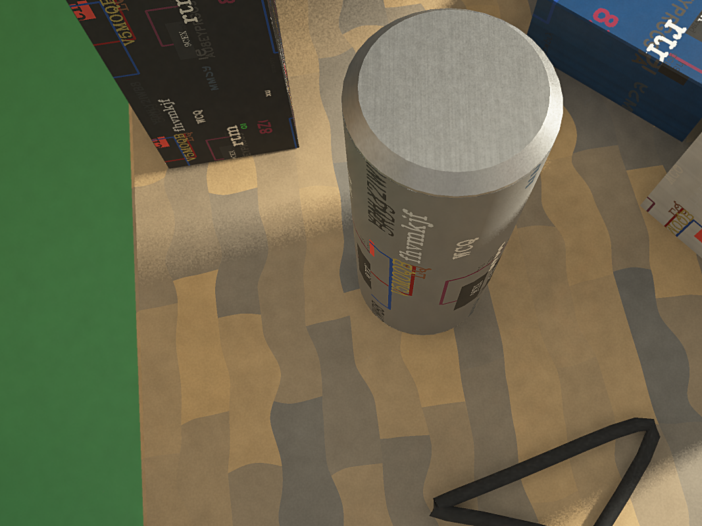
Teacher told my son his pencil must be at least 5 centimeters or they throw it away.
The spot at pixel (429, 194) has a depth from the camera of 15 centimeters.
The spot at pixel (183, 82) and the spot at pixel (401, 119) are 13 centimeters apart.
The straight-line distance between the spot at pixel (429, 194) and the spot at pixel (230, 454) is 15 centimeters.
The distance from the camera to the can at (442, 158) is 15 centimeters.
